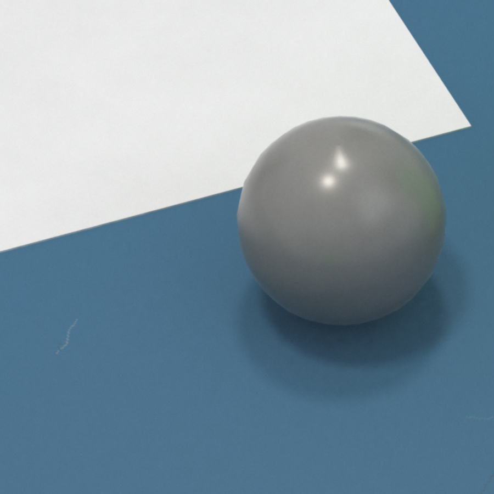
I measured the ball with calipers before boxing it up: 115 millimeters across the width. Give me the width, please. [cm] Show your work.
Physical size ≈ 11.5 cm (from the question)
No estimate is needed, so the answer is 11.5 cm.
